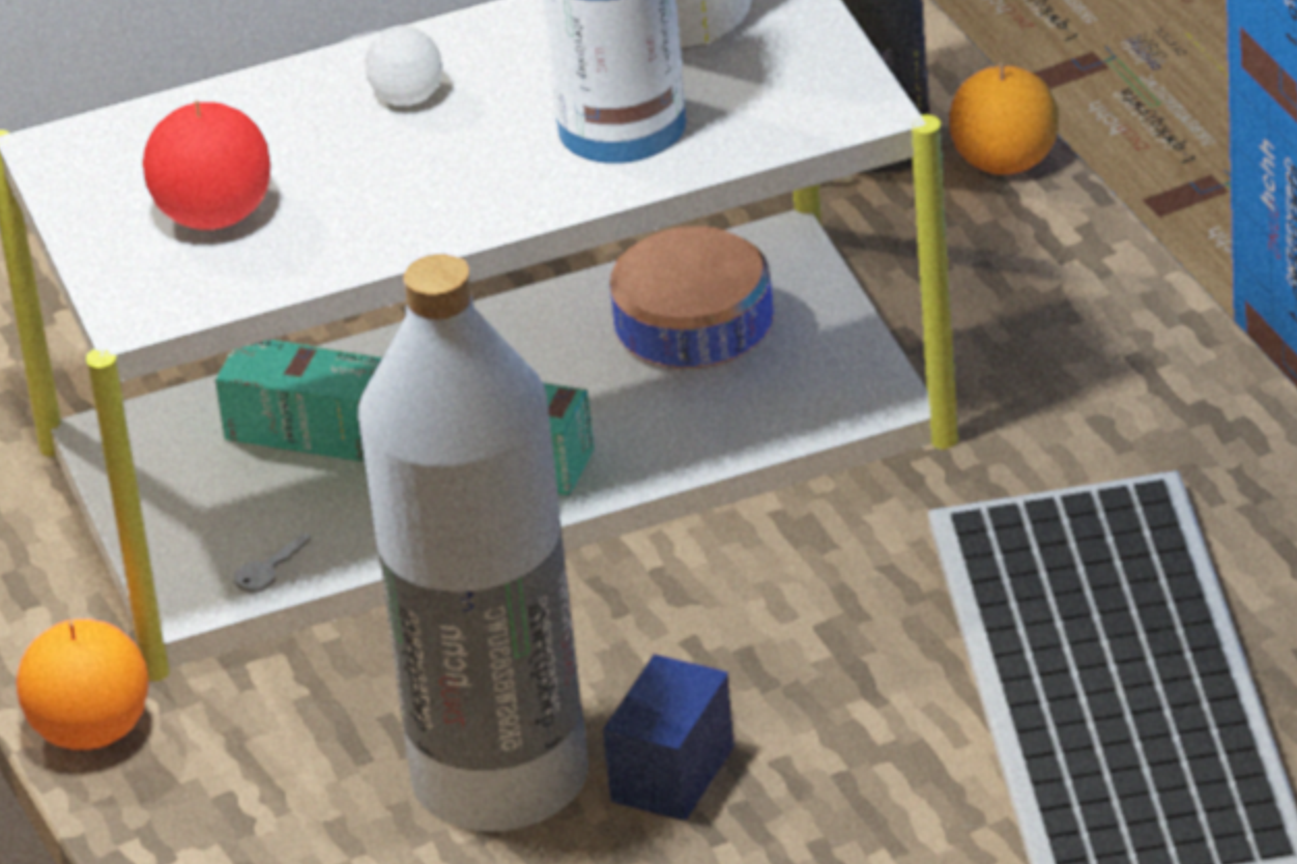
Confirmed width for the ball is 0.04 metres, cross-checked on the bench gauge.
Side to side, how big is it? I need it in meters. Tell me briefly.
The physical width of the ball comes out to 0.04 metres.
